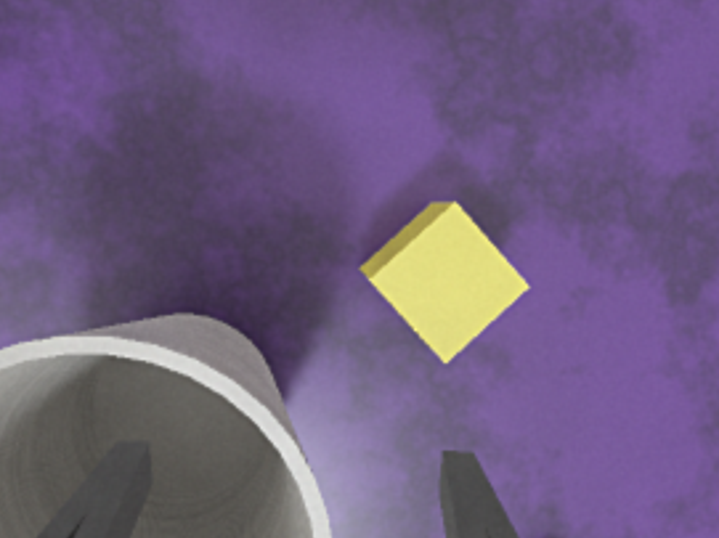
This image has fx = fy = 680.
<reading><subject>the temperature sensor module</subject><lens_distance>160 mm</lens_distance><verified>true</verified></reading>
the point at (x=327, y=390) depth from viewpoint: 224 mm.
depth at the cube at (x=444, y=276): 191 mm.
